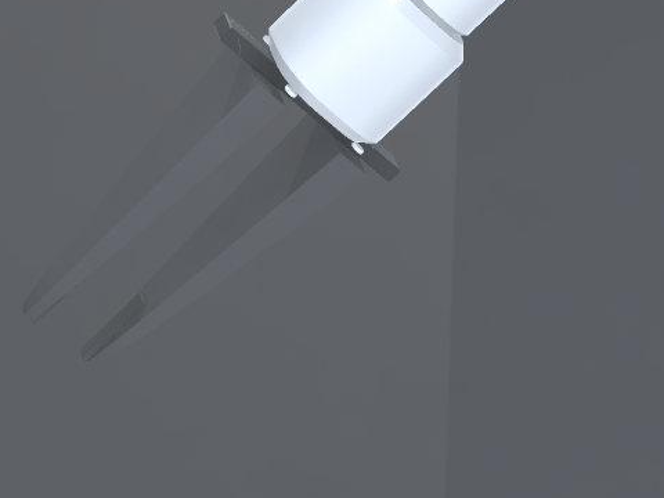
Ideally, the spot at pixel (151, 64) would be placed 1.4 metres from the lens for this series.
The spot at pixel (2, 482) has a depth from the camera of 1.28 metres.
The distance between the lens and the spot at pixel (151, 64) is 1.37 metres.
